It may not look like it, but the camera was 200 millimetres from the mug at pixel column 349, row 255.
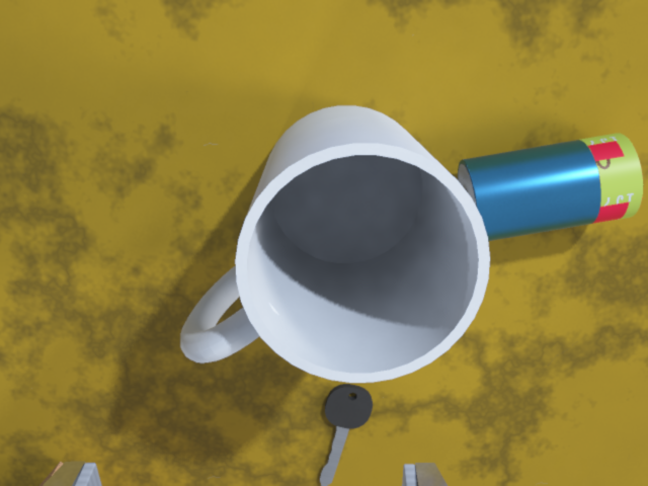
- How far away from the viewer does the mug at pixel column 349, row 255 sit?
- 200 millimetres
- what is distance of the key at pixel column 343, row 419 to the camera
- 219 millimetres
